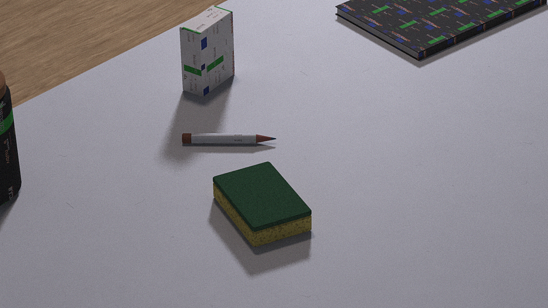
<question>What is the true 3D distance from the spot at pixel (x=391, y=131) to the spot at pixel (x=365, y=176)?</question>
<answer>10 cm</answer>
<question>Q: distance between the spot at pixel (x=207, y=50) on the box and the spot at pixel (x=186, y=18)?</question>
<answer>203 cm</answer>
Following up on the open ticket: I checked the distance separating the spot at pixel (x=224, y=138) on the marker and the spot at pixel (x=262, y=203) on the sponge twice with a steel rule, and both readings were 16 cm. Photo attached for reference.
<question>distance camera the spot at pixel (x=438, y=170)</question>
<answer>178 cm</answer>
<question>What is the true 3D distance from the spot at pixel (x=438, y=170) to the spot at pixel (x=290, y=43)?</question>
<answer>33 cm</answer>
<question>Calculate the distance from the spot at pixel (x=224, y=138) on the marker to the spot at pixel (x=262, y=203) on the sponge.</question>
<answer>16 cm</answer>
